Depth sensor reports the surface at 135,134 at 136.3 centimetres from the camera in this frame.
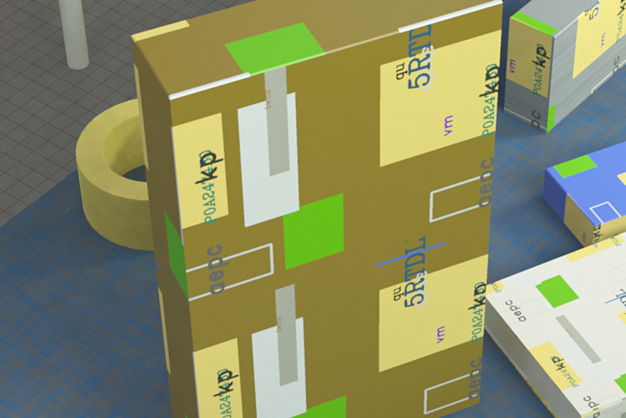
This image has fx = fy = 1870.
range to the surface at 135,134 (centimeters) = 136.3
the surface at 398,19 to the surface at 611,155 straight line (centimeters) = 40.1
